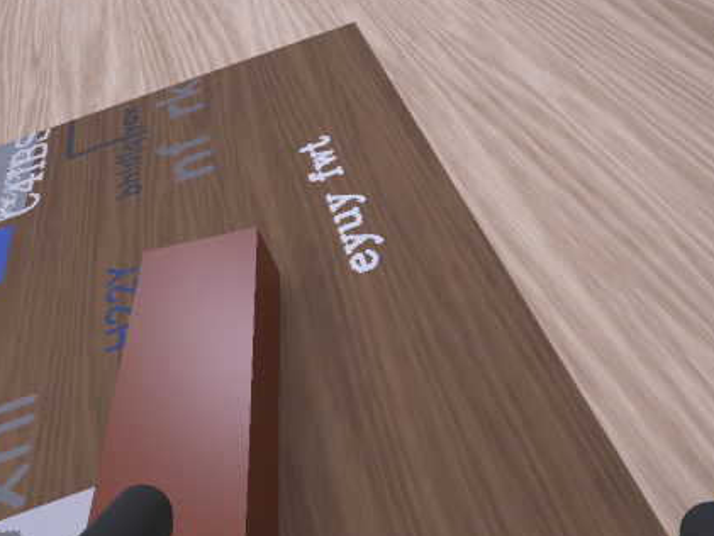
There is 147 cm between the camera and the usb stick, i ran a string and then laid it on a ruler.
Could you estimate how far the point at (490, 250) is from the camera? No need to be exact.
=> The point at (490, 250) sits about 24 cm away.
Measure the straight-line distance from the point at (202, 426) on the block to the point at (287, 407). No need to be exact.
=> ~4 cm
